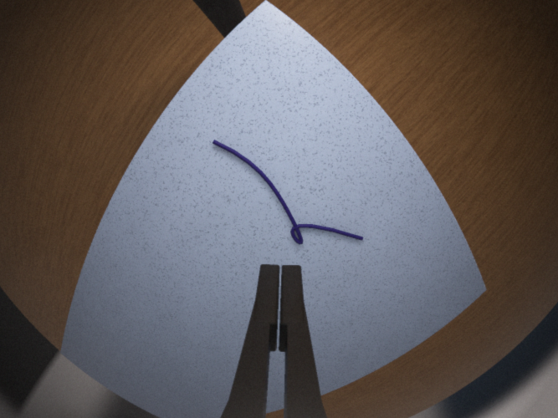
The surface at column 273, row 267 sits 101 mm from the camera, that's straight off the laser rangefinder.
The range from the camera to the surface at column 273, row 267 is 101 mm.
